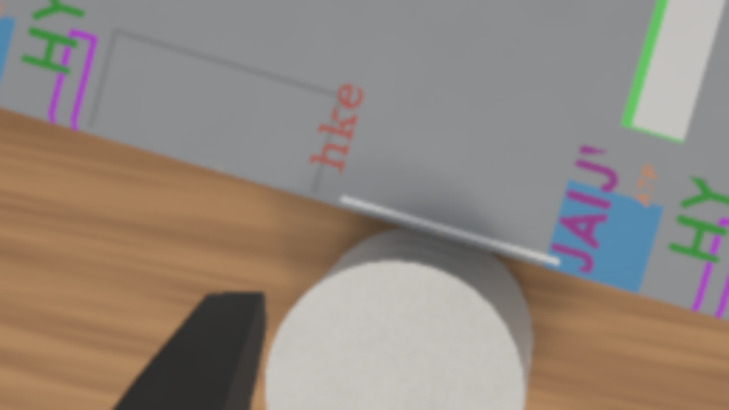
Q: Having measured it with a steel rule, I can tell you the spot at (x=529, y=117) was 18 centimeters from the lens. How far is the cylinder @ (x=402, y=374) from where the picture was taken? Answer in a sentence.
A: The depth is 18 centimeters.
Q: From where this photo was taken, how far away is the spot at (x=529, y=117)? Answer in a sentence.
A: No need to estimate: it's 18 centimeters.
